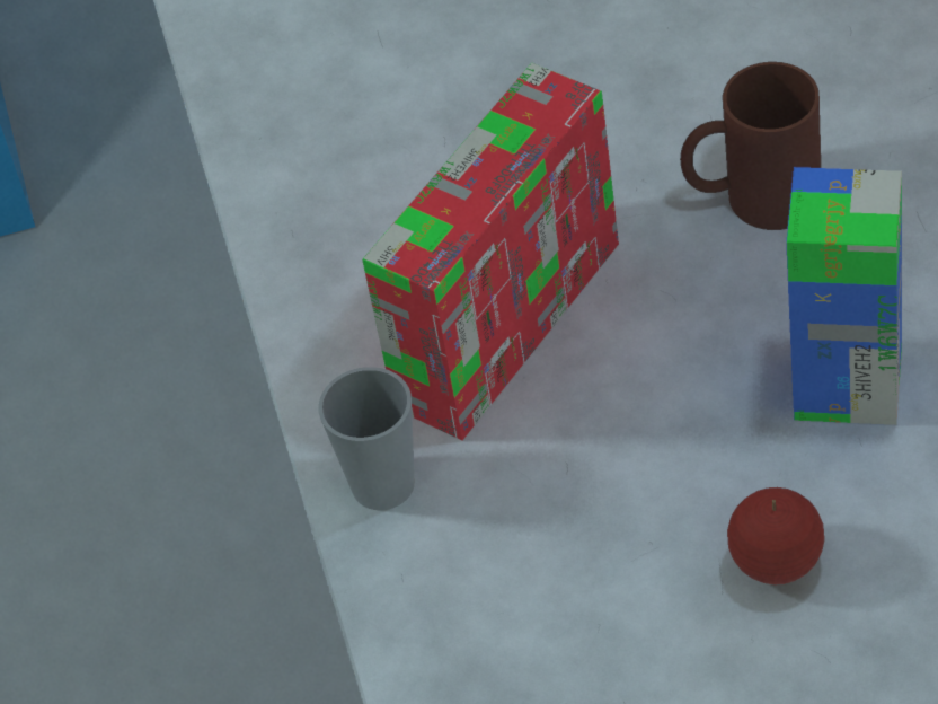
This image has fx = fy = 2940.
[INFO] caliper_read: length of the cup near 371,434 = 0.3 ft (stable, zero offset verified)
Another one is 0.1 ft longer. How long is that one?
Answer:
0.4 ft.
